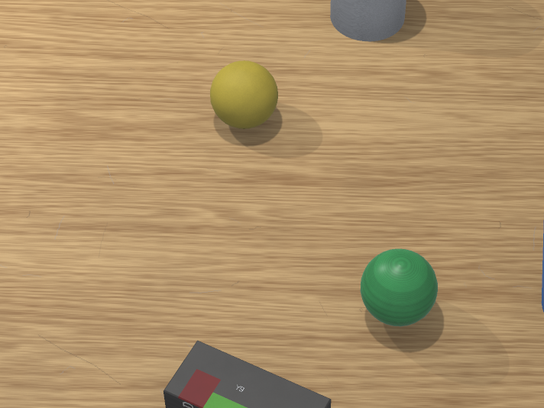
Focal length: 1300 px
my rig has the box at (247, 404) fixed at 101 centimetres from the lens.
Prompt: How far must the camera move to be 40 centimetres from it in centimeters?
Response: 61 centimetres

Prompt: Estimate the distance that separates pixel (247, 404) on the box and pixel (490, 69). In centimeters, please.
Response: 46.1 centimetres

